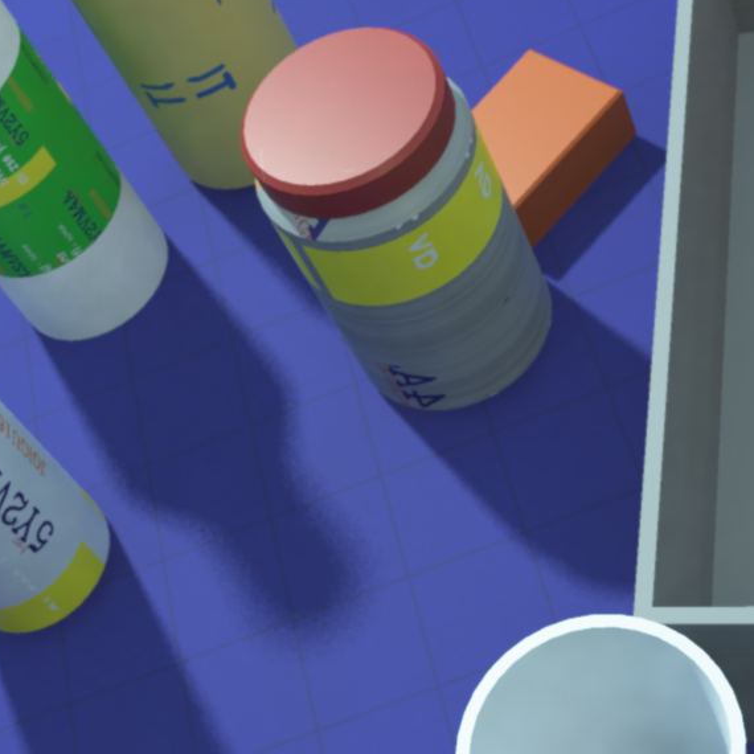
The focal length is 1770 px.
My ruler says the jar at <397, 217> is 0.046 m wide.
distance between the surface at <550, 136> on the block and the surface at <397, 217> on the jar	0.084 m
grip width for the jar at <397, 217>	0.046 m
